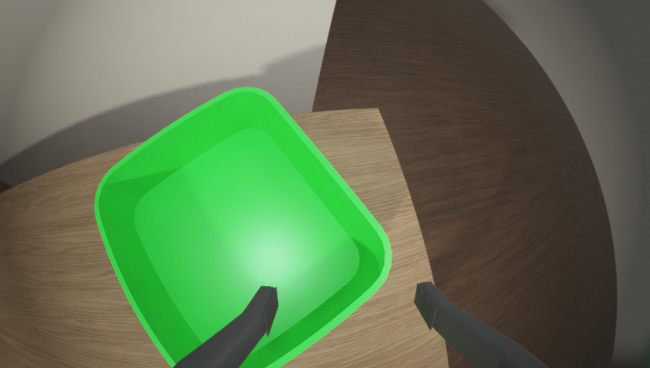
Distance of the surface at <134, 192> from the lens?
9 inches
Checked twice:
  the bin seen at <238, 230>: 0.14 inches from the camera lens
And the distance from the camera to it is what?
I think there's been a mix-up: it looks like 11 inches, not 0.14 inches.
